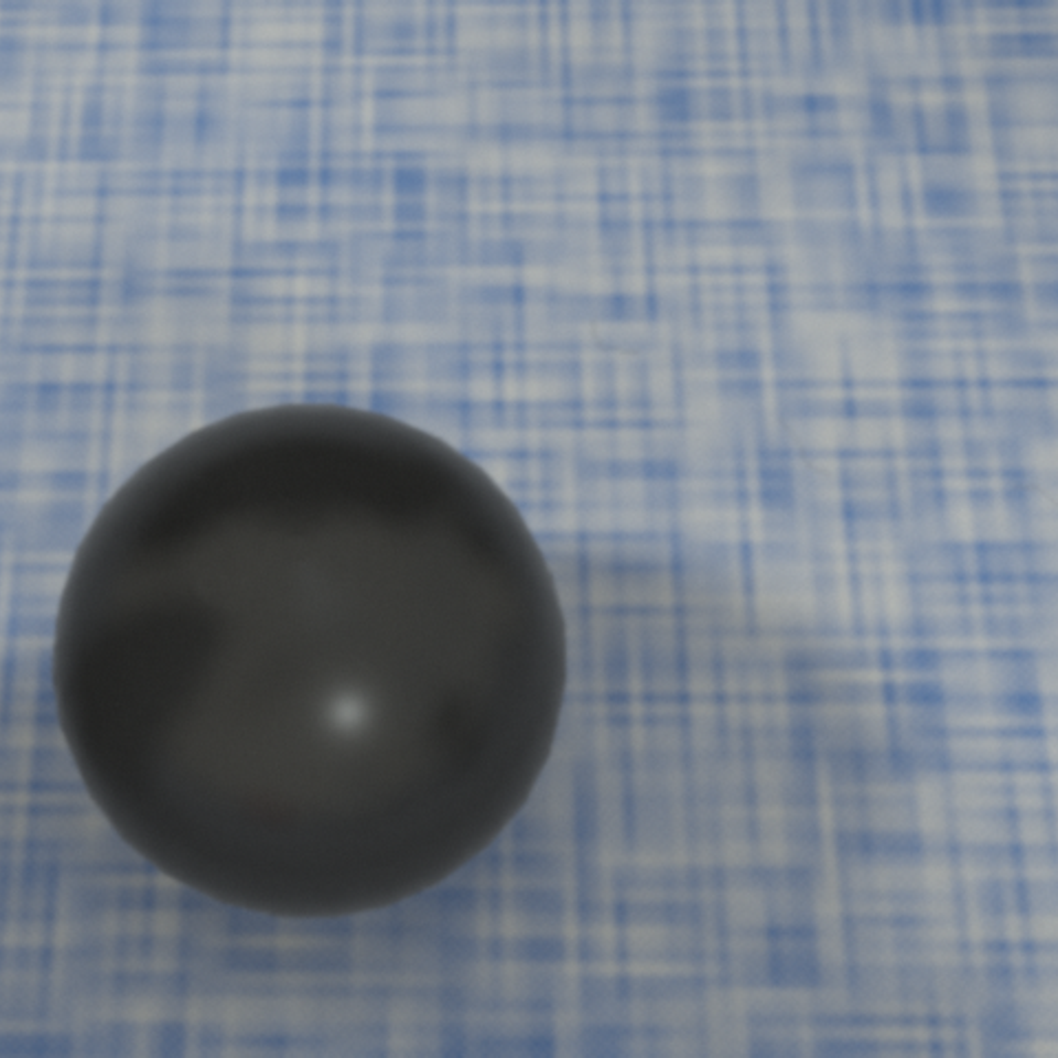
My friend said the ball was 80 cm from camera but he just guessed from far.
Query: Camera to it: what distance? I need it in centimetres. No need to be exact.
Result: 26
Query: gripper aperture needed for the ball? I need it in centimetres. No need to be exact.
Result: 6
